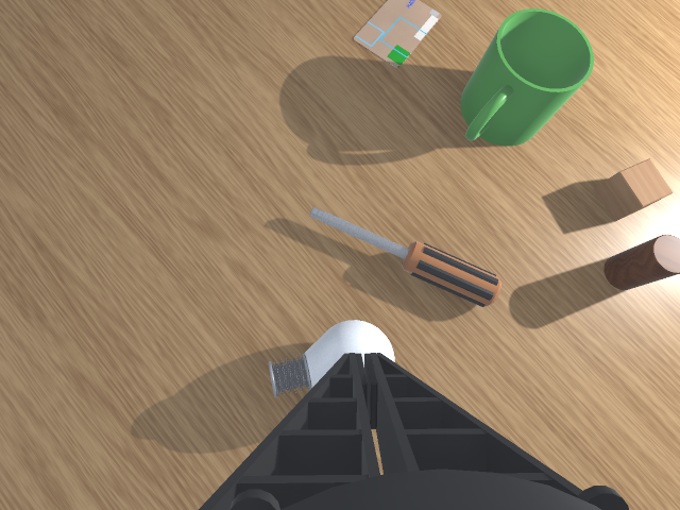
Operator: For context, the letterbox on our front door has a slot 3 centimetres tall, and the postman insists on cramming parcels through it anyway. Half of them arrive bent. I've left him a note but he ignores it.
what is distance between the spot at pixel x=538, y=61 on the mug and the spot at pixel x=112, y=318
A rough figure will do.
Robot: 43 centimetres
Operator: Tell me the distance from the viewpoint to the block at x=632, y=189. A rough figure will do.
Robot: 38 centimetres
